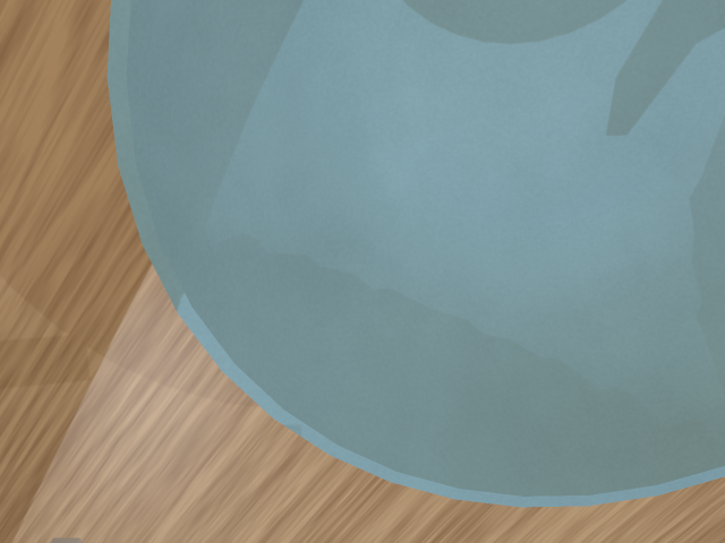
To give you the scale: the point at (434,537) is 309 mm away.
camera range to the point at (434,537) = 309 mm
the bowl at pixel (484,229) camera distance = 243 mm
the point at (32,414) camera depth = 269 mm
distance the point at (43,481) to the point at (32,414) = 32 mm
